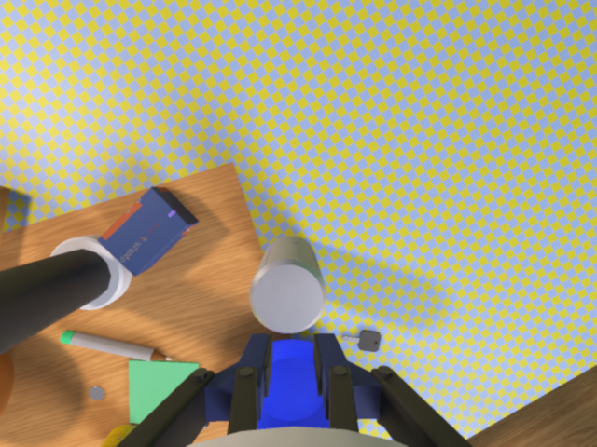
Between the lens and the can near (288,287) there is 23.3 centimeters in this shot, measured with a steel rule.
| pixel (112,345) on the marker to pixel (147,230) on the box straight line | 16.4 centimeters |
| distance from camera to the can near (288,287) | 23.3 centimeters |
